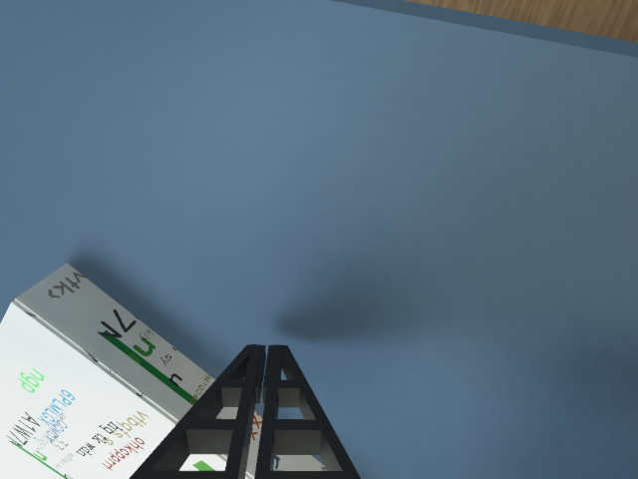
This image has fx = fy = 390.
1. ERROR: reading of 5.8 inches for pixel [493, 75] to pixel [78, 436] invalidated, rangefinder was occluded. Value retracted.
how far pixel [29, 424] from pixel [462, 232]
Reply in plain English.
approx 6.4 inches
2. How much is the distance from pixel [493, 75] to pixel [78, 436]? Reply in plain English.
About 6.5 inches apart.
